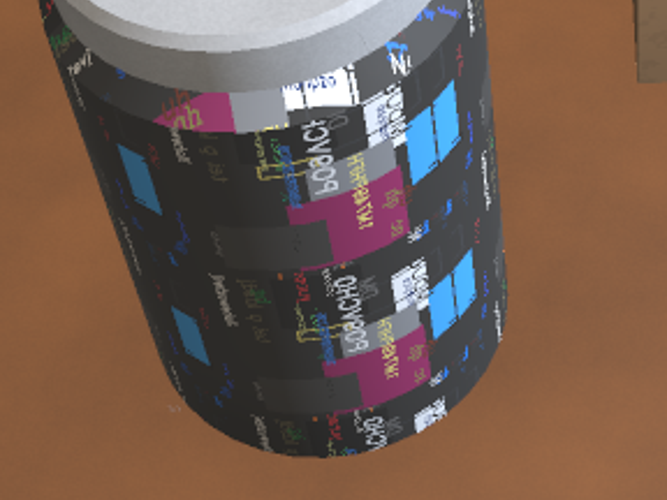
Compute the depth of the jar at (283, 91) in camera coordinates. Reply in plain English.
13.6 inches or so.

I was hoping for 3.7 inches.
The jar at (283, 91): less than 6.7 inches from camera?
no

